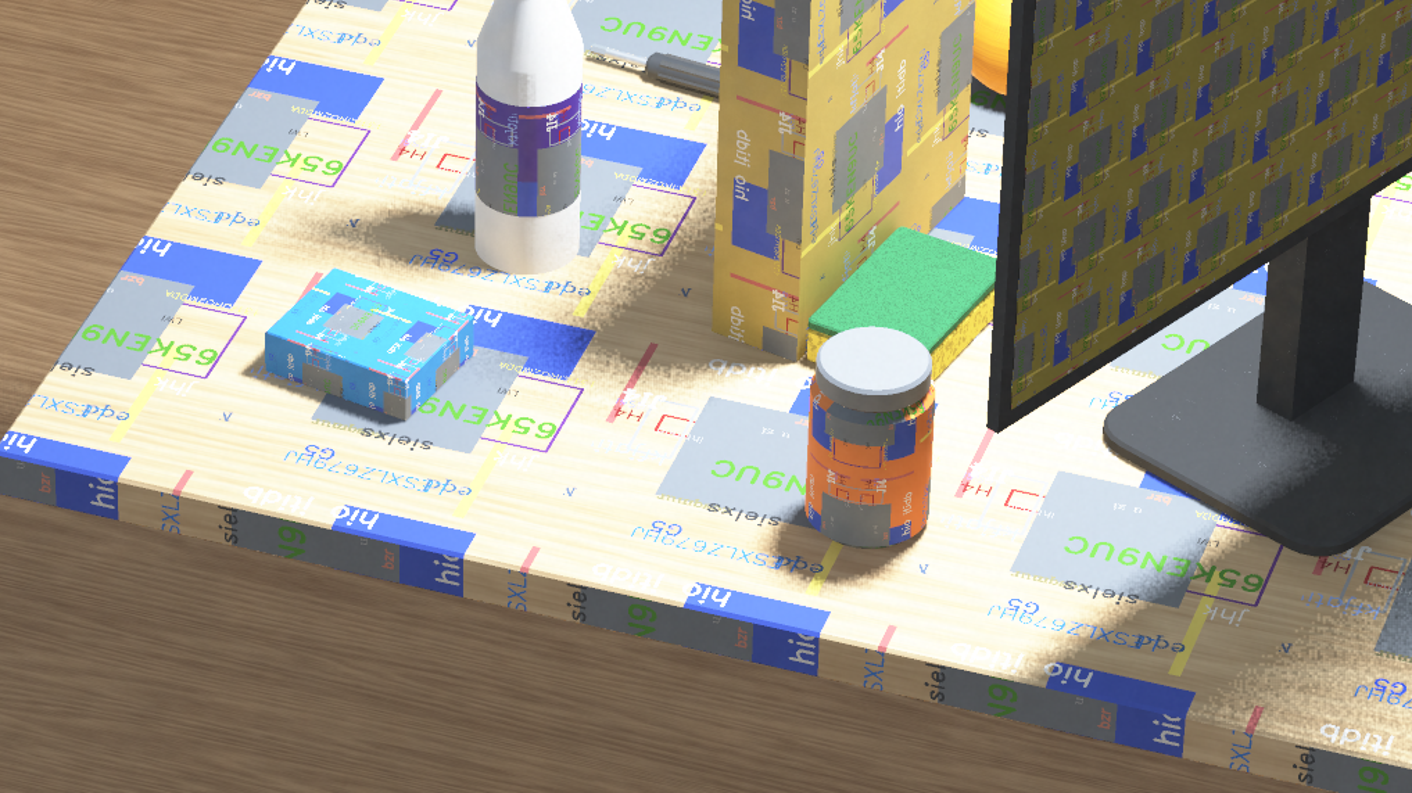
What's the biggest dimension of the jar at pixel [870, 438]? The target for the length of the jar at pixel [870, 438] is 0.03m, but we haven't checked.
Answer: about 0.12m
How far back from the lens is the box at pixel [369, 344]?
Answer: about 3.96m
